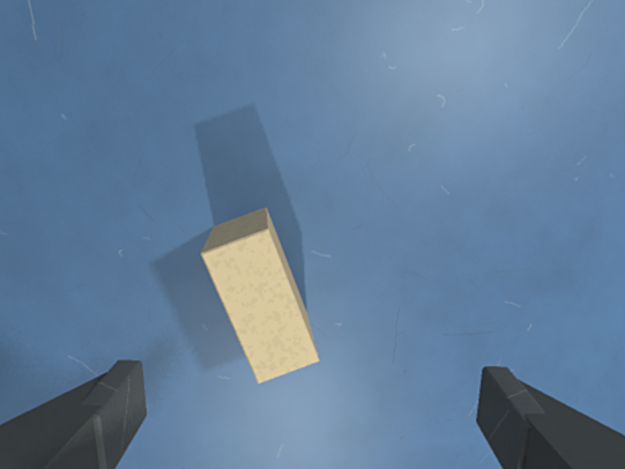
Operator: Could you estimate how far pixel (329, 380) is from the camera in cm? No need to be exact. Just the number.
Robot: 28
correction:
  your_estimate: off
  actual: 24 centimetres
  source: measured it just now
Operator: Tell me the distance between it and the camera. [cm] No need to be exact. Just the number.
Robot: 24
